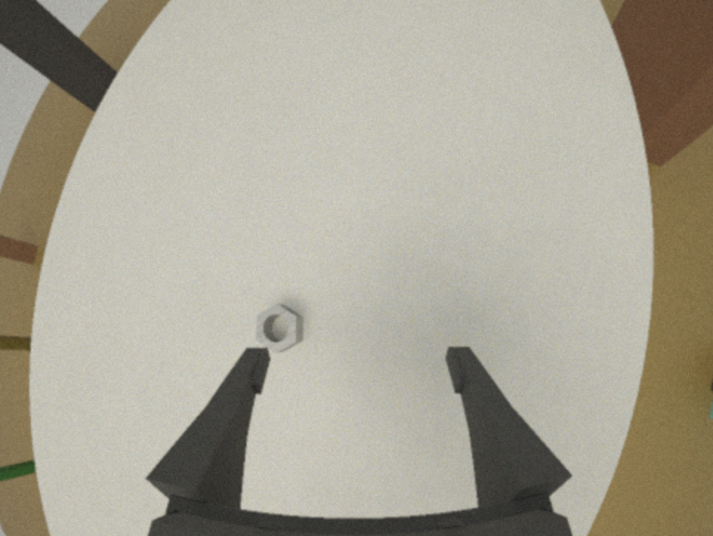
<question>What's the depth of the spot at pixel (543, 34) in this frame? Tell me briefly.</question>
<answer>Looks like 20.6 cm.</answer>
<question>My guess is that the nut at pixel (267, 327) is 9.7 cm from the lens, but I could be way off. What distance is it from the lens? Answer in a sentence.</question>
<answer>The camera is 19.1 cm from the nut at pixel (267, 327).</answer>
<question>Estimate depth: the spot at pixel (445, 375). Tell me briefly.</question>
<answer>Somewhere near 17.5 cm.</answer>
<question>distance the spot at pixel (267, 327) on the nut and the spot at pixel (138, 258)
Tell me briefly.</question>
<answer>roughly 14.2 cm</answer>
